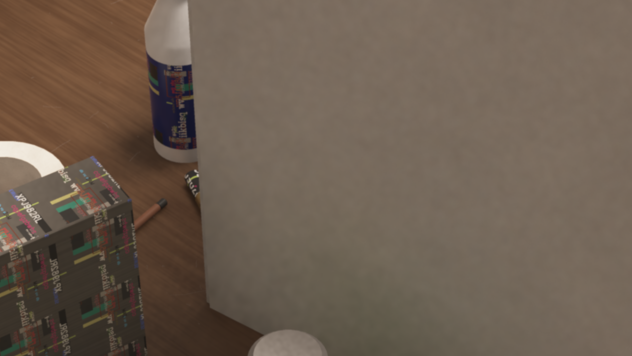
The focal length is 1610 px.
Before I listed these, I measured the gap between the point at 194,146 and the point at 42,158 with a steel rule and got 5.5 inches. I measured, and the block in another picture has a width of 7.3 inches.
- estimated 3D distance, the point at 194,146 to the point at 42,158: 5.5 inches
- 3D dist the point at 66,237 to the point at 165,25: 11.1 inches
